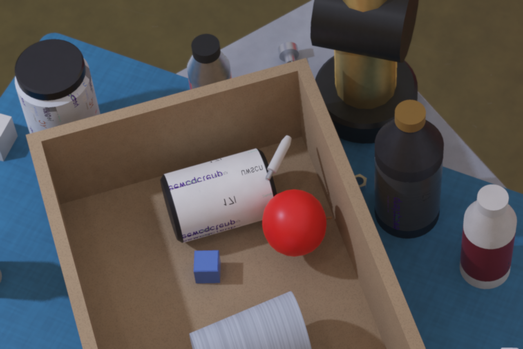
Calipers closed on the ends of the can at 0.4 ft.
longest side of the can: 0.4 ft
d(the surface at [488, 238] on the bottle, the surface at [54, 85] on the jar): 1.7 ft
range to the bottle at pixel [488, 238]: 5.4 ft
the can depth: 5.7 ft
